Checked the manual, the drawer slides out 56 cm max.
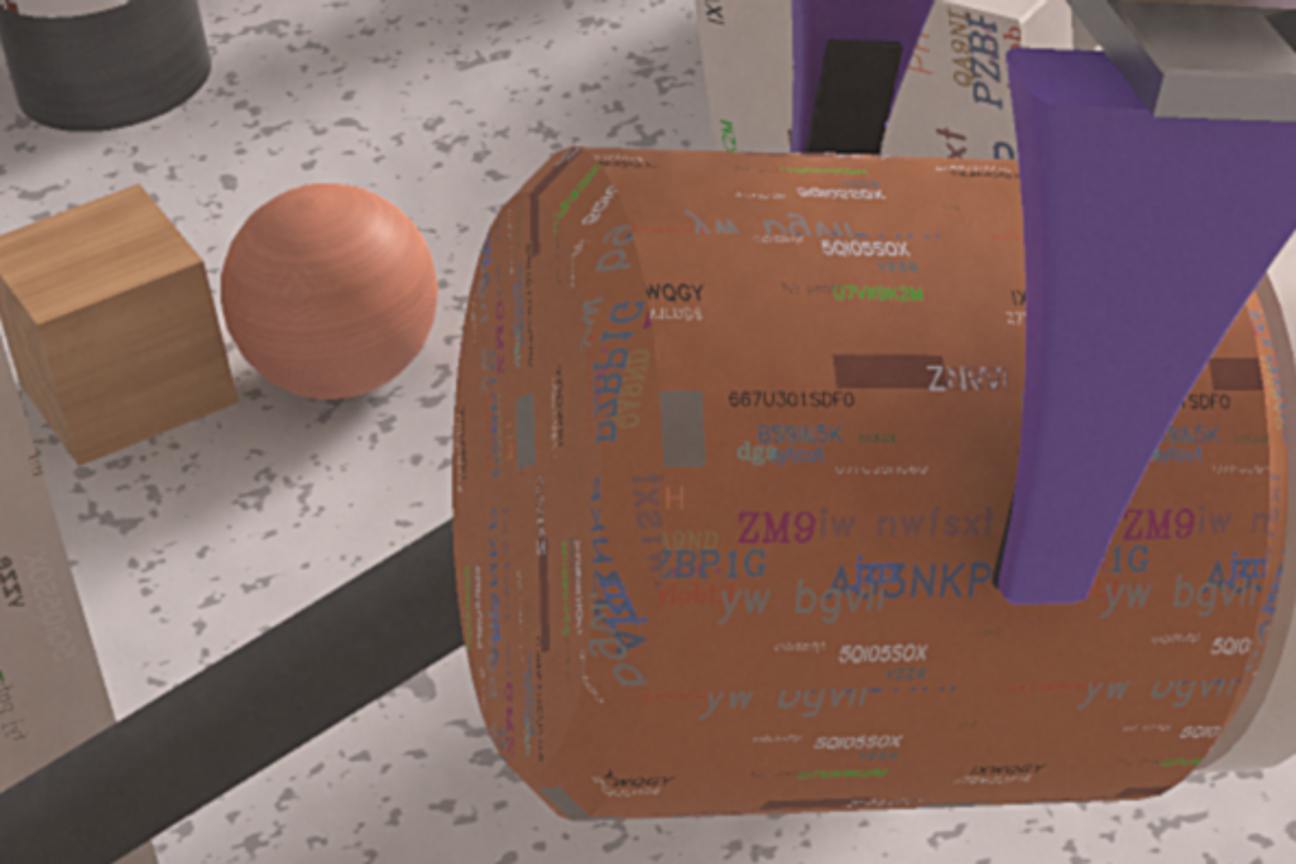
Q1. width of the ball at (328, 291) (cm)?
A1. About 5.5 centimetres.

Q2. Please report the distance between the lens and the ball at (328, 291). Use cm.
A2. About 89.4 centimetres.

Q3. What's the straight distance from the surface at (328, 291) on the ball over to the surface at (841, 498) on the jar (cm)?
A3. About 48.8 centimetres.

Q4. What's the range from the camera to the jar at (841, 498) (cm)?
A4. About 42.7 centimetres.

